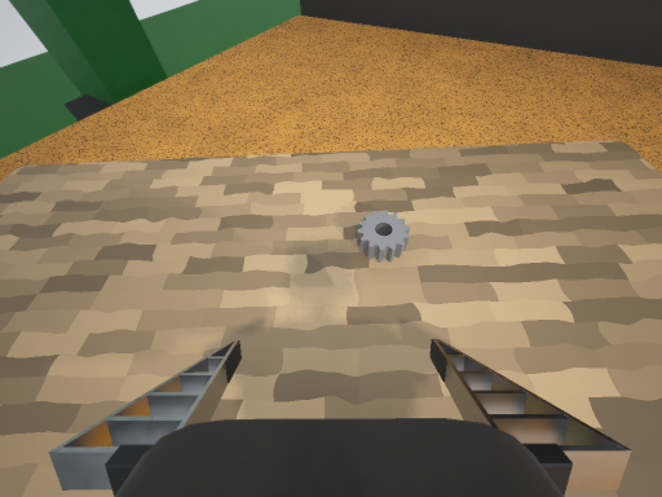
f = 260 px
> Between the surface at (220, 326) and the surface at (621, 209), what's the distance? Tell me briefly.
Roughly 34.6 cm.
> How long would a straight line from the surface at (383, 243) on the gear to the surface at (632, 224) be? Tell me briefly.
Approximately 21.4 cm.
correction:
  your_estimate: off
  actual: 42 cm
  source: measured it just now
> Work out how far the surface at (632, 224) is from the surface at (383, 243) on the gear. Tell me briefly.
Straight line: 42 cm.
